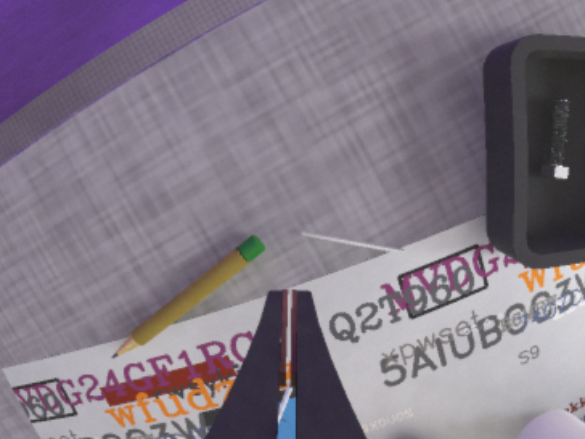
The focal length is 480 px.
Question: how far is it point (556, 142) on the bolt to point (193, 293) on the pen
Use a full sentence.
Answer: From point (556, 142) on the bolt to point (193, 293) on the pen it is 215 mm.

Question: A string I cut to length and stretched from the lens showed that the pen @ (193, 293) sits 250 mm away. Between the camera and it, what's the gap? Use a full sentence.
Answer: The z-distance from the camera to the pen @ (193, 293) is 250 mm.

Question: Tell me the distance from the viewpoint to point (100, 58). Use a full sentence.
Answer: Point (100, 58) has a depth from the camera of 810 mm.

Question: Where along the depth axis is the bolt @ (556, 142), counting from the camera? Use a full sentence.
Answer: The distance from the camera to the bolt @ (556, 142) is 239 mm.

